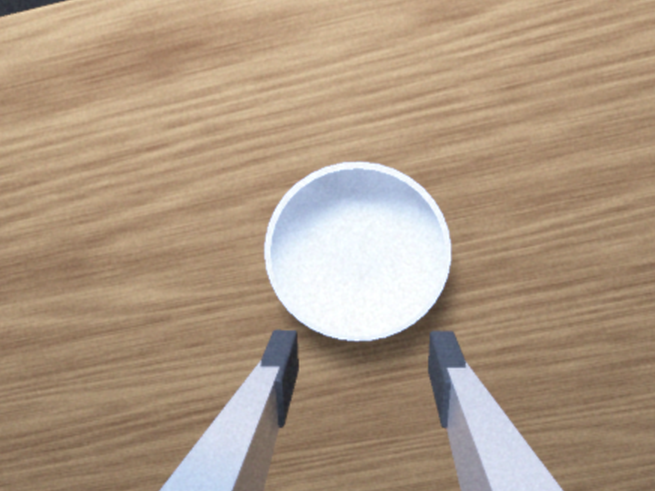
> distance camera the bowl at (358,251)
11.3 inches
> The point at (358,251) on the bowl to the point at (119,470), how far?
9.8 inches
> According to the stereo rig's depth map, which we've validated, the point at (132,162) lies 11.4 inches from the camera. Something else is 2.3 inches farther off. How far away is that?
13.7 inches
